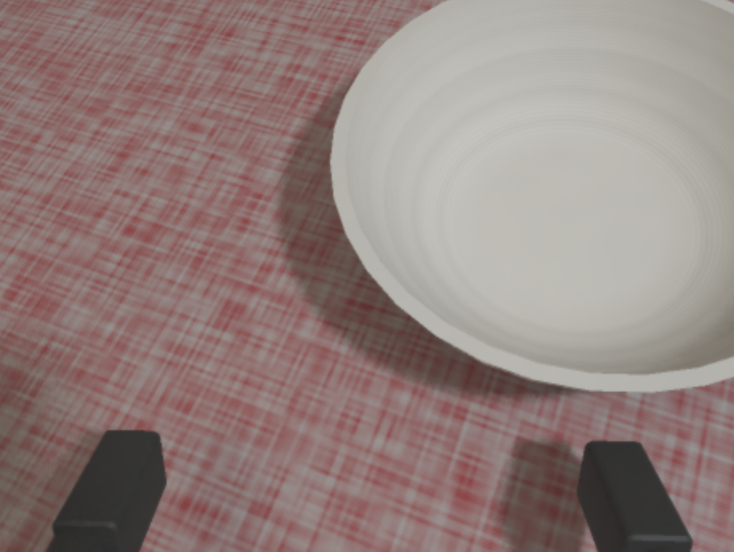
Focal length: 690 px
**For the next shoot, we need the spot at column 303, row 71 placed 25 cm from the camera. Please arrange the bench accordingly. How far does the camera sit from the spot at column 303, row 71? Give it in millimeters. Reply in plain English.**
The depth of the spot at column 303, row 71 is 196 mm.

